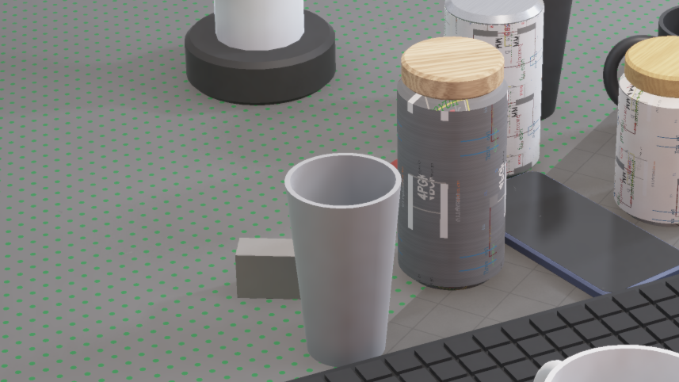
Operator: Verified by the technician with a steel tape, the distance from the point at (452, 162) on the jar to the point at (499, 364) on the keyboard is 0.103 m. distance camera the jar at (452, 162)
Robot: roughly 0.995 m
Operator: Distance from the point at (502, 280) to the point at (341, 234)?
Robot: roughly 0.138 m
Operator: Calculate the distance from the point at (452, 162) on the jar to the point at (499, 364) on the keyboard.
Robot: 0.103 m
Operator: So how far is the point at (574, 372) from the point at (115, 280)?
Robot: roughly 0.305 m
